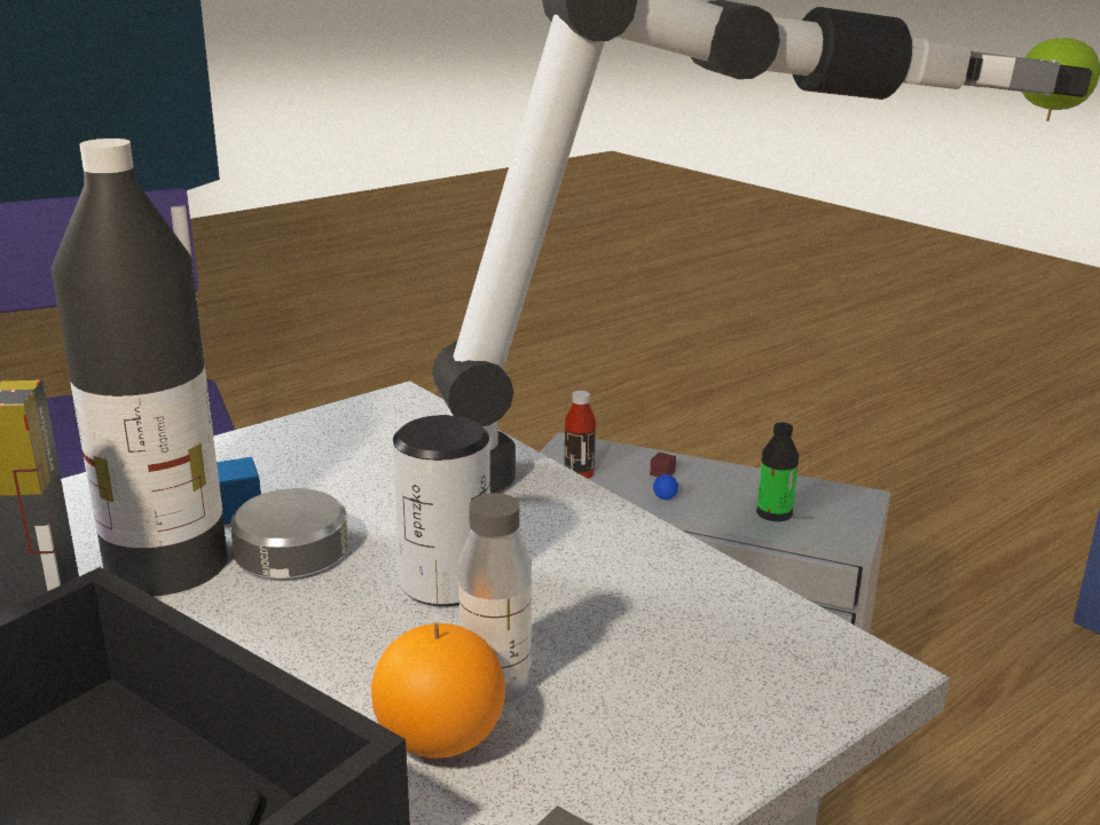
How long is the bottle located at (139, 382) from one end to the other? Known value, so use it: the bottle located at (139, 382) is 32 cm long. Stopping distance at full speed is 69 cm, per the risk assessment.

I'll go with the given 32 cm.

